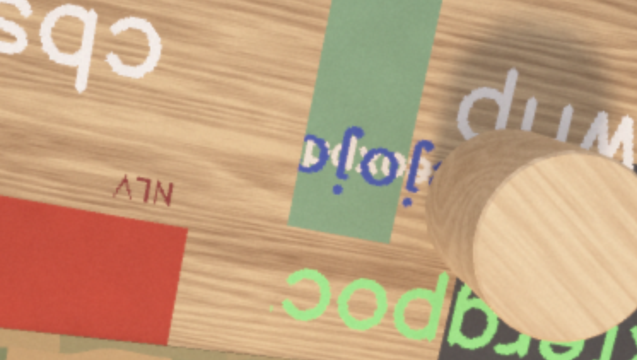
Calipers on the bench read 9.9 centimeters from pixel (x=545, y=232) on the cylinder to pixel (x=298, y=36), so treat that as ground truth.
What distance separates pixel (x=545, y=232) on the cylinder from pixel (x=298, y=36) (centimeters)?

9.9 centimeters

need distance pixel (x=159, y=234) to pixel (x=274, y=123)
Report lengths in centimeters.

5 centimeters

